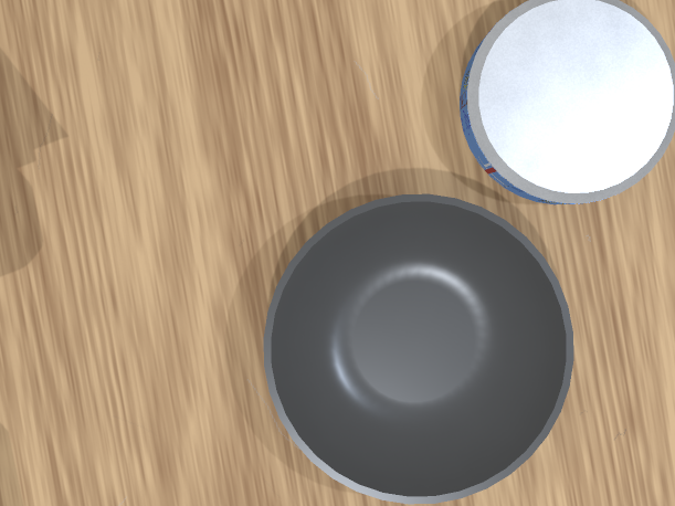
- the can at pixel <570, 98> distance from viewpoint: 42.3 cm
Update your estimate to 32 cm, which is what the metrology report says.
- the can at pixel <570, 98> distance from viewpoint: 32 cm
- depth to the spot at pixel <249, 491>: 35 cm
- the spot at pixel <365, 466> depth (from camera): 33.4 cm
